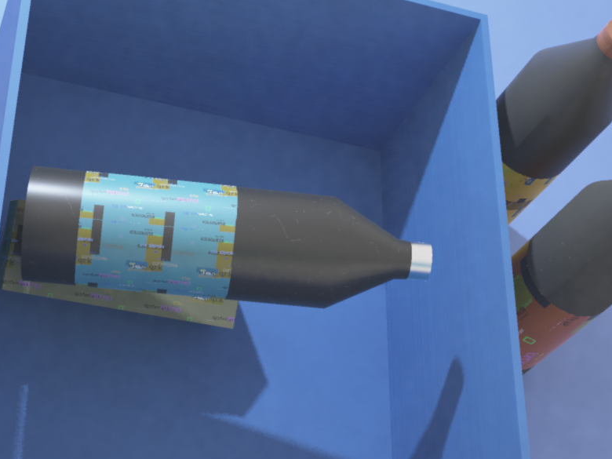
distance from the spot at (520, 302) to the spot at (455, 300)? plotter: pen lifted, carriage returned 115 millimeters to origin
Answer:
I'd say 72 millimeters.
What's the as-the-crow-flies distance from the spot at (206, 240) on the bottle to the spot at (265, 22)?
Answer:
About 267 millimeters, straight-line.
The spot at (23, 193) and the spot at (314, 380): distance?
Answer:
The distance is about 306 millimeters.
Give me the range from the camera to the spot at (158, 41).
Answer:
It's about 1162 millimeters away.
